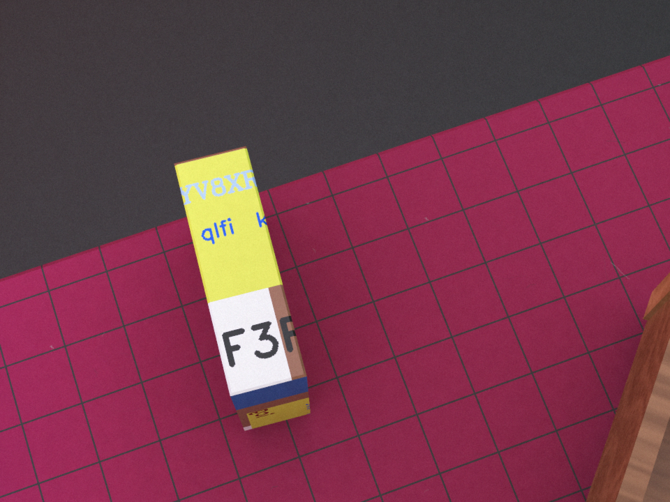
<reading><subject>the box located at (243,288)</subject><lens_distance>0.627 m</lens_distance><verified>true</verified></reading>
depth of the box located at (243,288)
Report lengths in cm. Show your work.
Depth = 62.7 cm (your figure)
Answer: 62.7 cm
